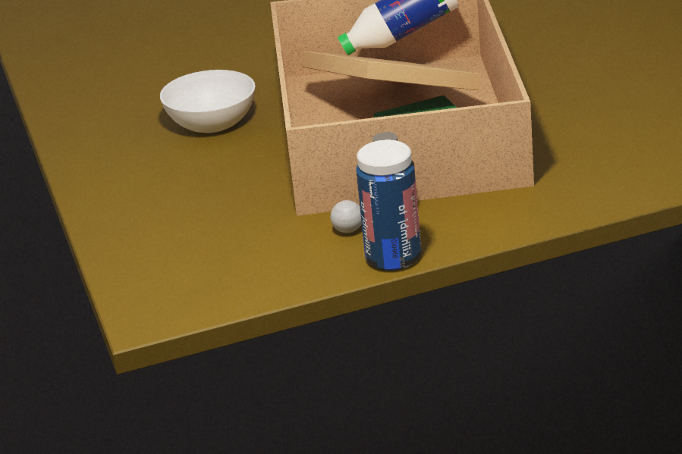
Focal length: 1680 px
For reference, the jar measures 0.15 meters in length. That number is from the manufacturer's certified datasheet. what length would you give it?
0.15 meters
